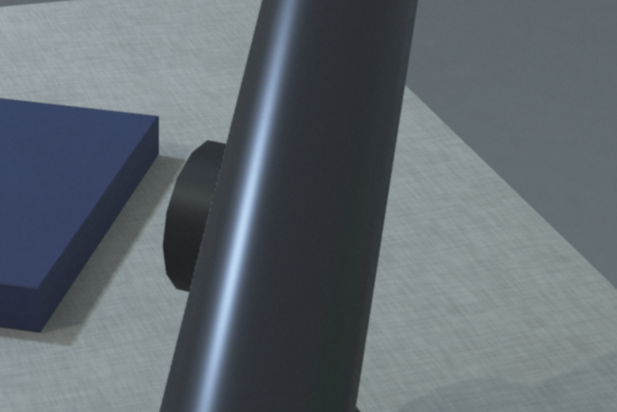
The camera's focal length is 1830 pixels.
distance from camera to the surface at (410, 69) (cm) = 318.2
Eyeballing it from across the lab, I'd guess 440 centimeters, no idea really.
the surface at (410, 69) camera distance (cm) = 318.2
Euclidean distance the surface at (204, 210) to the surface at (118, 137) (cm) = 34.9
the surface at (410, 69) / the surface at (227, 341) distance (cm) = 274.9
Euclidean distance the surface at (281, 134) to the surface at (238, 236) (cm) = 3.9
